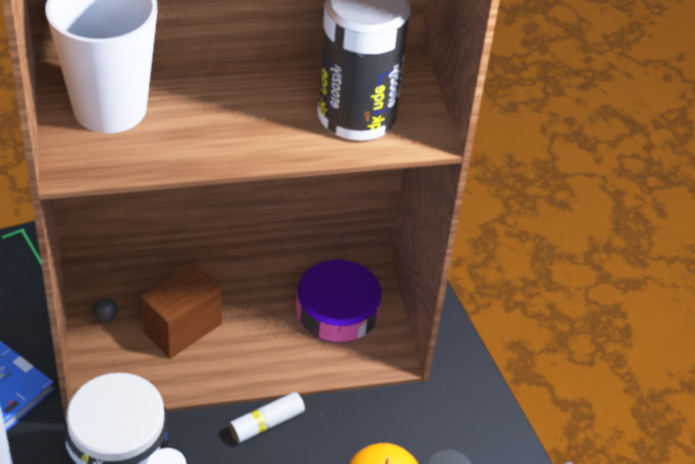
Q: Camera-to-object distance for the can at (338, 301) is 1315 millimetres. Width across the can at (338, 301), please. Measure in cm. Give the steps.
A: Depth ≈ 131.5 cm, as given
Opposite edges: (296, 301), (380, 301)
Apparent size = 380 - 296 = 84 px
Focal length ≈ 1320 px
Physical size = depth · apparent size / focal length = 131.5 · 84 / 1320 = 8.4 cm
